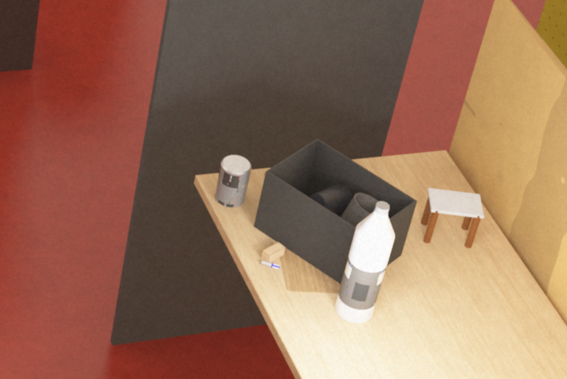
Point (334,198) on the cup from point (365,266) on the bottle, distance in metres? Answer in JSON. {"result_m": 0.28}
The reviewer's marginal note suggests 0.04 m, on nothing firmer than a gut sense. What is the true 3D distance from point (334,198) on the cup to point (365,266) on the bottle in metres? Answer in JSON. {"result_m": 0.28}
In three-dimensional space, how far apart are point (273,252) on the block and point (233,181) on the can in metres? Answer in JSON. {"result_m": 0.21}
